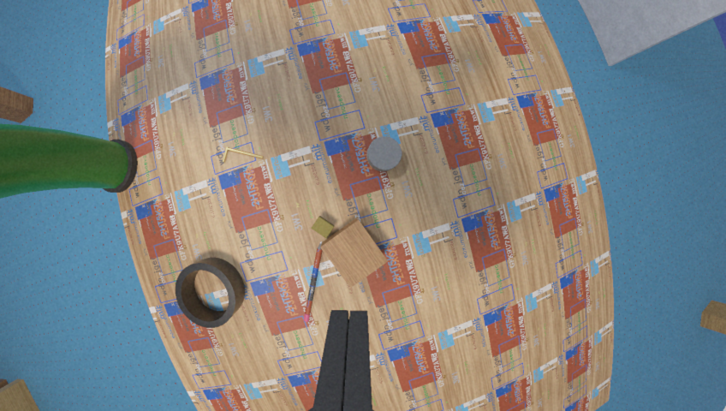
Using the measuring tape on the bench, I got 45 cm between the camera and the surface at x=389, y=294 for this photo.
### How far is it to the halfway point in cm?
22.5

